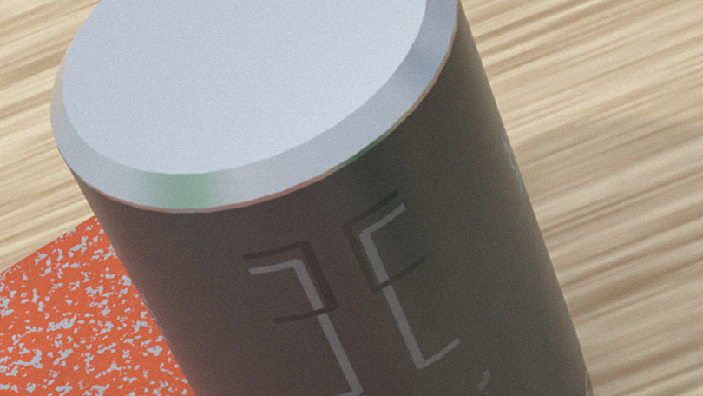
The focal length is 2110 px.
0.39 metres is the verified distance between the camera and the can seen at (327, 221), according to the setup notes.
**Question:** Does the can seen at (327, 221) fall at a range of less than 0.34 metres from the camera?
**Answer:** no

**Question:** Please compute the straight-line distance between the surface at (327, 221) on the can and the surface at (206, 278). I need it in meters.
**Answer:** 0.03 metres

